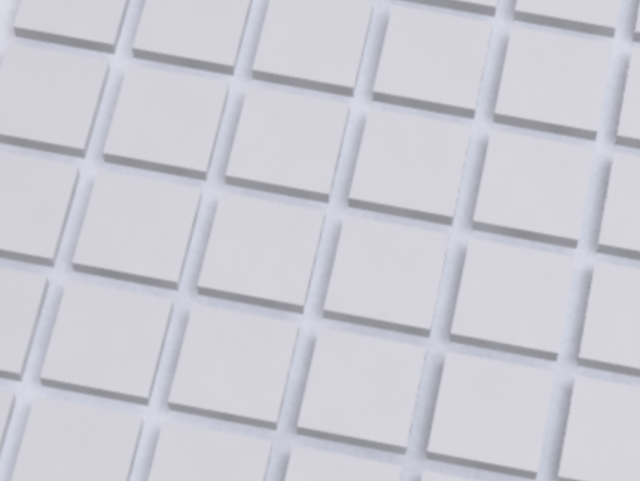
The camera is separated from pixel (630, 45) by 0.39m.
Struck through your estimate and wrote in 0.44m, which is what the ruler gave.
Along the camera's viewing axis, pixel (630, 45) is 0.44m out.
